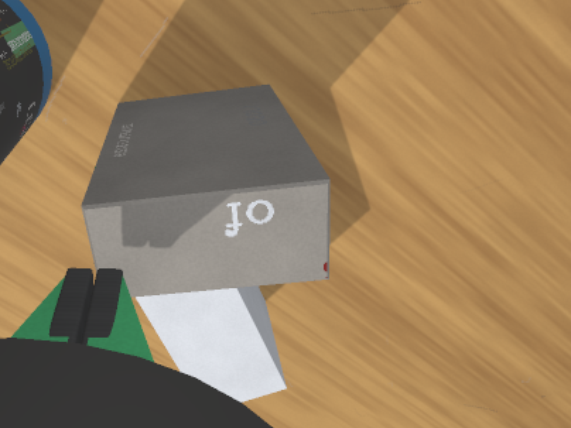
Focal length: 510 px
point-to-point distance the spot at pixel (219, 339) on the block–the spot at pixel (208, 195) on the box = 9 centimetres
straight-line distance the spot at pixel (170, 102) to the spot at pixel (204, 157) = 6 centimetres
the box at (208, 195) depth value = 12 centimetres
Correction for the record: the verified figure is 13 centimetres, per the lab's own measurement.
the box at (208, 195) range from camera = 13 centimetres
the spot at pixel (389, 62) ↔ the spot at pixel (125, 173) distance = 13 centimetres
